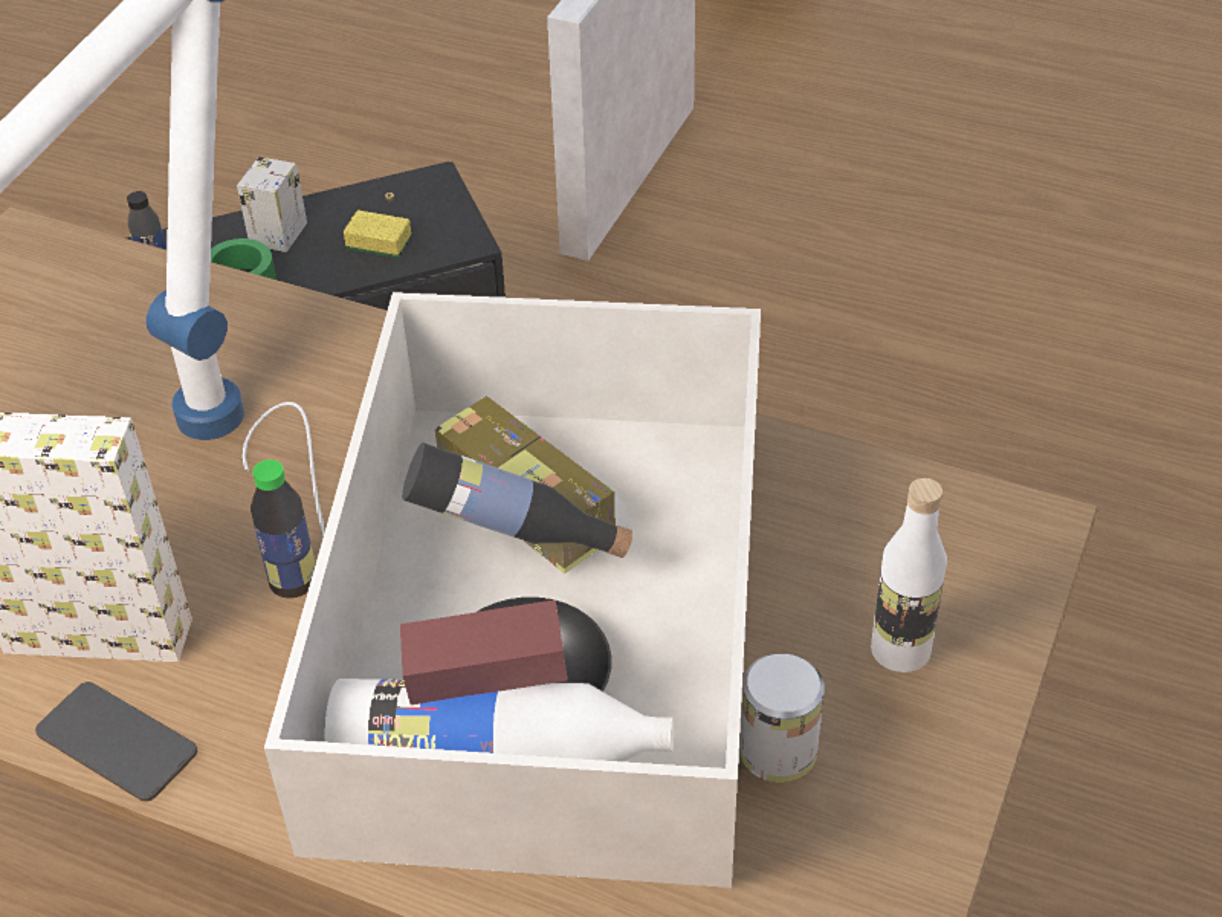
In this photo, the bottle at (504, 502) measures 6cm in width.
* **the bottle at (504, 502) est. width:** 6cm
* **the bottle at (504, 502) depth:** 173cm
